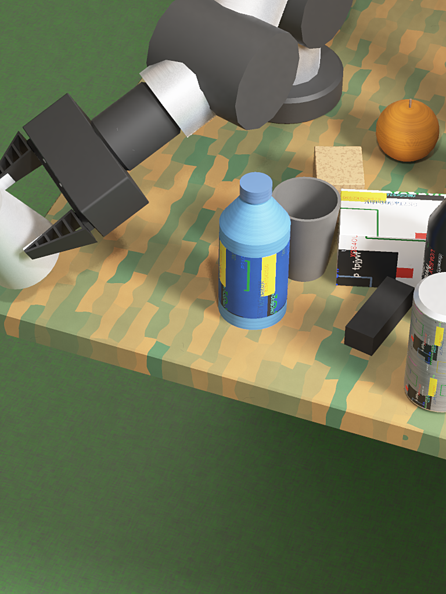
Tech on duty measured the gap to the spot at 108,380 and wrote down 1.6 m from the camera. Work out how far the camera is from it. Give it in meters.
Using the given value, 1.6 m.
